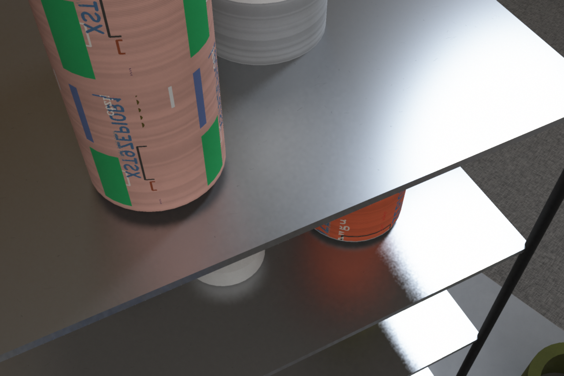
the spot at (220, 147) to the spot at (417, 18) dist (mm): 163
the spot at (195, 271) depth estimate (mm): 281
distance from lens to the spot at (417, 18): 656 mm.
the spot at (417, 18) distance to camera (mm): 656
